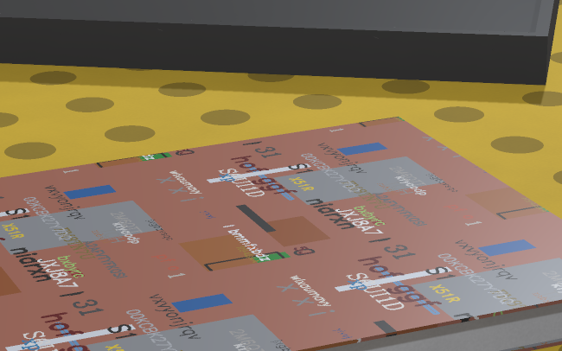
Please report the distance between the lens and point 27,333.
494 millimetres
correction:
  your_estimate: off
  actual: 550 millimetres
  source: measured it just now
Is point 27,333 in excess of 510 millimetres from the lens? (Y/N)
Y
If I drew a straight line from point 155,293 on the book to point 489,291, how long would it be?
95 millimetres
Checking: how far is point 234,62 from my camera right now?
819 millimetres
